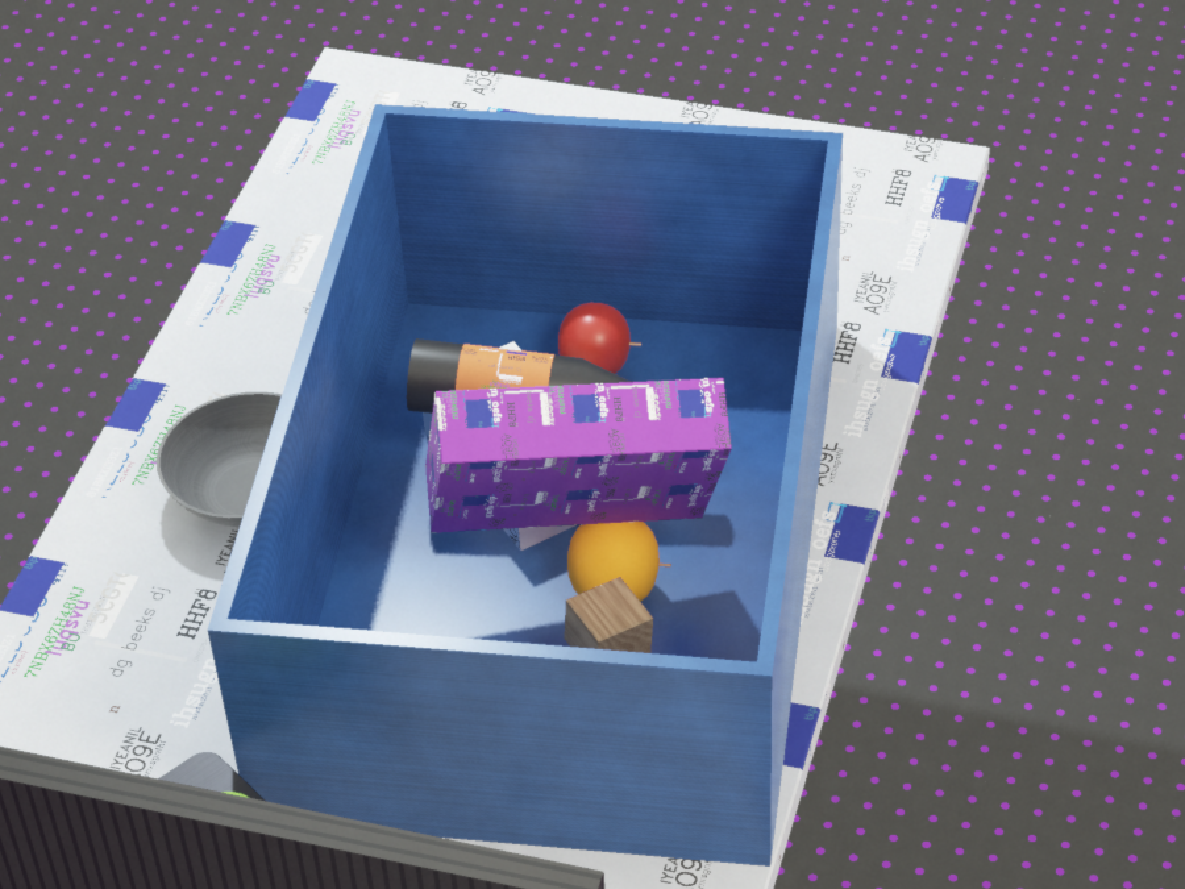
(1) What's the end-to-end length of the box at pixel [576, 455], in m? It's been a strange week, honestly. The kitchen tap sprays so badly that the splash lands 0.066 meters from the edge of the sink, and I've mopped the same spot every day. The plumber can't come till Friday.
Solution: 0.23
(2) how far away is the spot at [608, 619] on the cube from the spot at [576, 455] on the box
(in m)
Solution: 0.13
